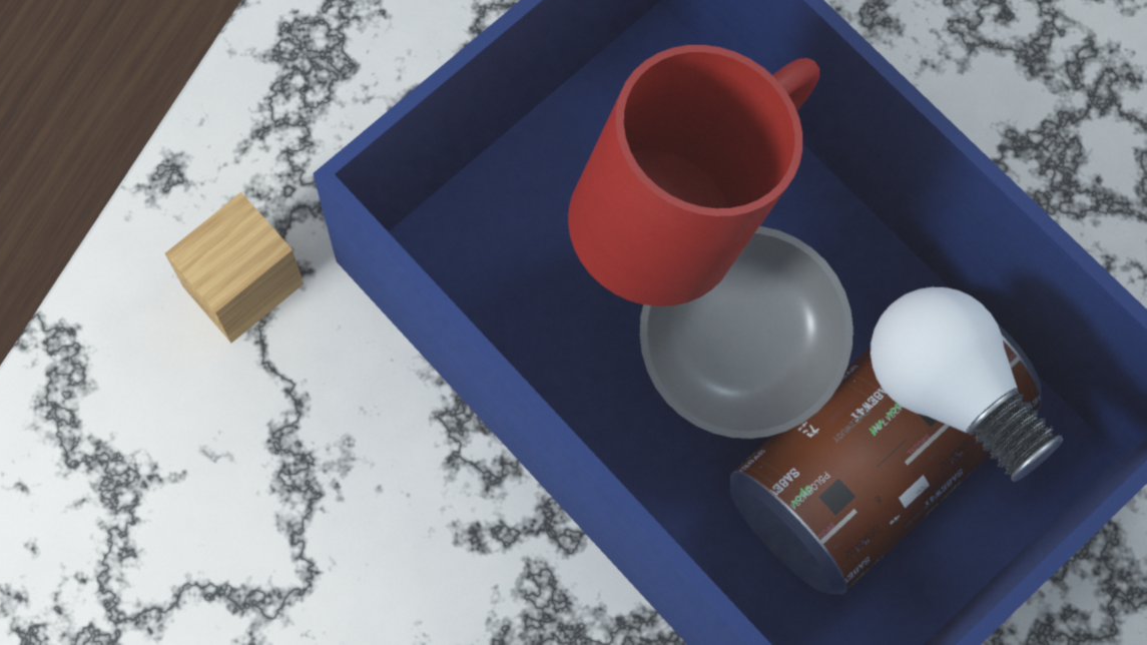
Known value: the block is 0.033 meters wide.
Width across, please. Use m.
0.033 meters, as you mentioned.
